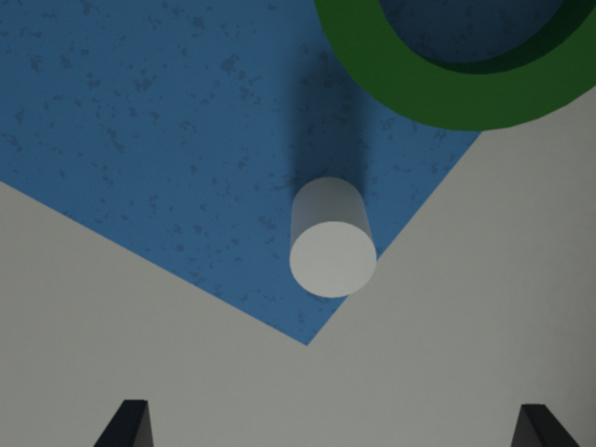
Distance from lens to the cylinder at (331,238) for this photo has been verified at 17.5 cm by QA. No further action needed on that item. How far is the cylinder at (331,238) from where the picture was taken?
Using the given value, 17.5 cm.

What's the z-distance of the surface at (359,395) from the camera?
The depth is 25.2 cm.

